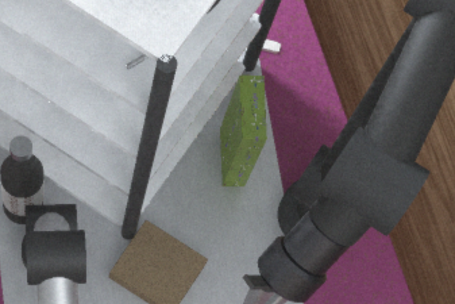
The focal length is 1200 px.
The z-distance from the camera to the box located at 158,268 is 1.74 m.
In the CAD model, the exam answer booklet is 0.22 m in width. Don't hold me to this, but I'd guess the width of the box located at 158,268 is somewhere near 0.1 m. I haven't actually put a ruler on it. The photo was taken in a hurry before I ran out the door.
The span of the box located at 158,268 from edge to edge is 0.11 m.
